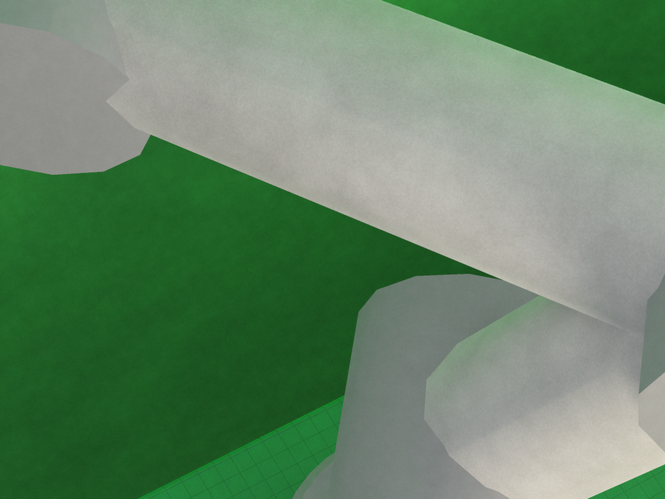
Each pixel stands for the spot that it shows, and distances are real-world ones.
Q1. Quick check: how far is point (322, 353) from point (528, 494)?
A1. approx. 29.5 in

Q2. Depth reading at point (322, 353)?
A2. approx. 58.5 in

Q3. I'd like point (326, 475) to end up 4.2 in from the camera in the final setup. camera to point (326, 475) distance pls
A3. approx. 35.9 in

